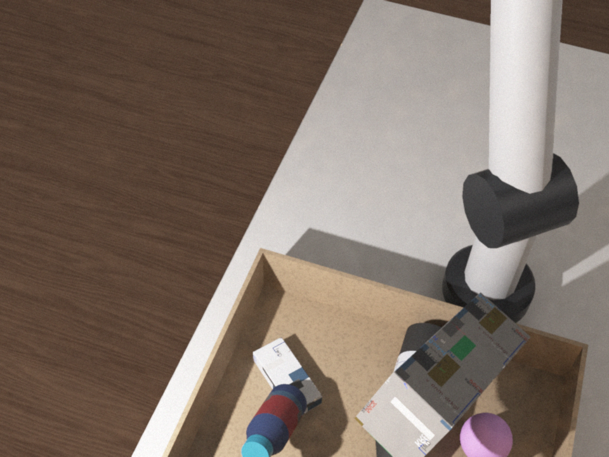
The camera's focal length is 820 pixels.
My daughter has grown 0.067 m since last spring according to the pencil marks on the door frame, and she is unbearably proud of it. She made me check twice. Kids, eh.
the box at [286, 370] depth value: 0.96 m
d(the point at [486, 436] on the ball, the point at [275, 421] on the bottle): 0.23 m
